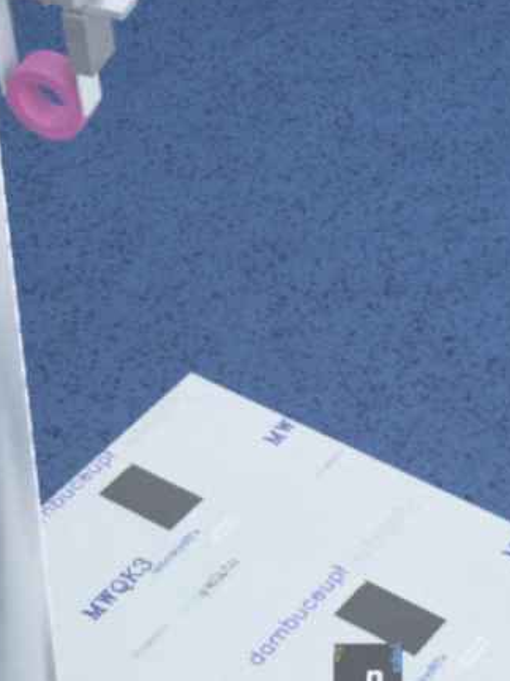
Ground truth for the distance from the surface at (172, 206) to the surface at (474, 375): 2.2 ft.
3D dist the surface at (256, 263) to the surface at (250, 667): 6.8 ft.
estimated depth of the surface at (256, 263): 12.4 ft.
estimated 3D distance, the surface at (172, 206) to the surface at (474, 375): 2.2 ft.
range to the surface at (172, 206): 12.8 ft.
